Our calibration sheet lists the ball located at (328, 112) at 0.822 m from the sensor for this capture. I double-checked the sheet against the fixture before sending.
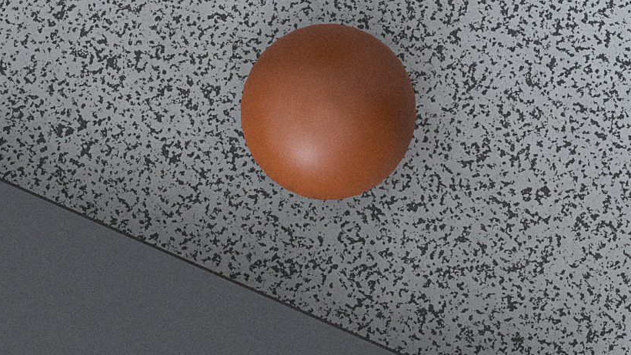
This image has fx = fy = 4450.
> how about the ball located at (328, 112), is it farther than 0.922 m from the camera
no
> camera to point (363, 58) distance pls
0.827 m
